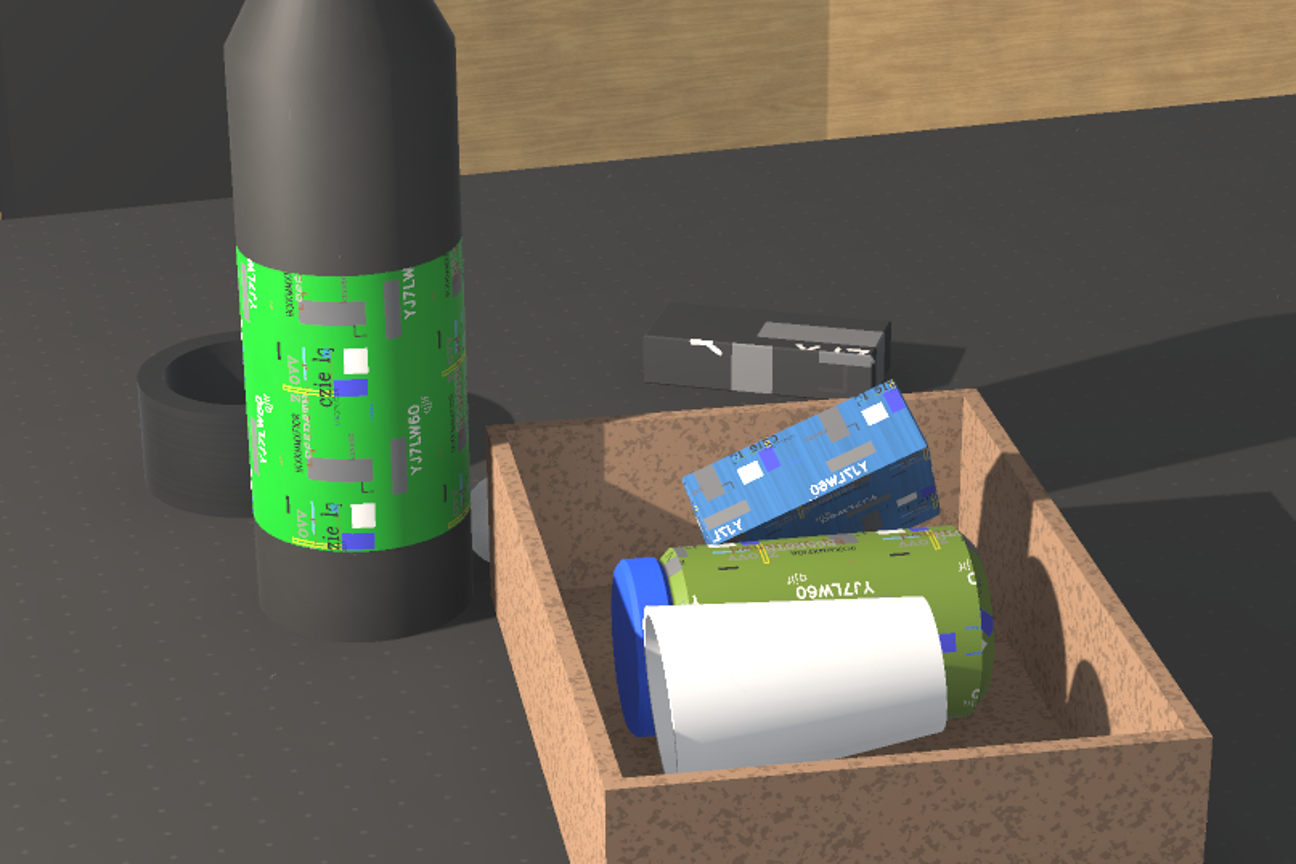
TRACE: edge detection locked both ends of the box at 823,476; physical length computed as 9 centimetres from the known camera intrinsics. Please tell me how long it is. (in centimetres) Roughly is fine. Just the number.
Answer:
9
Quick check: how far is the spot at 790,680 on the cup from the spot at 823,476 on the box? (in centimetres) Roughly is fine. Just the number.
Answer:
12
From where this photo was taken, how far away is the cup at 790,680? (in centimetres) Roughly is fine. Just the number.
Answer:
118
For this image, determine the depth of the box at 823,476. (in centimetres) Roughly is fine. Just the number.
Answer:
127
